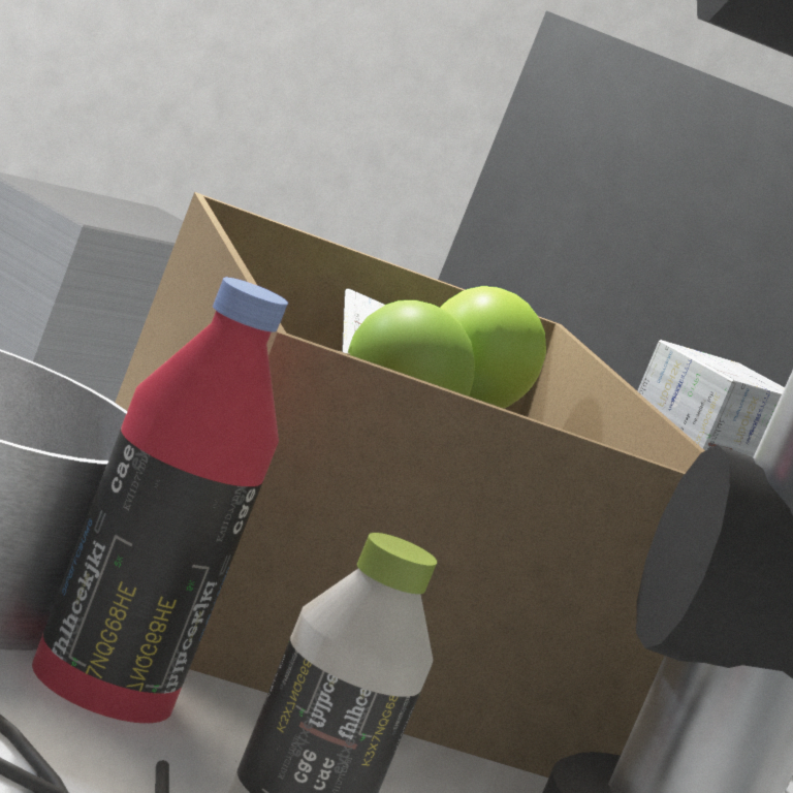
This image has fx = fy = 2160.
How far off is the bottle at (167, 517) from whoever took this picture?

The depth at the bottle at (167, 517) is 924 millimeters.

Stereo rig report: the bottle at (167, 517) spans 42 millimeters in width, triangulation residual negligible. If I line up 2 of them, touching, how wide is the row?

That comes to 84 millimeters.

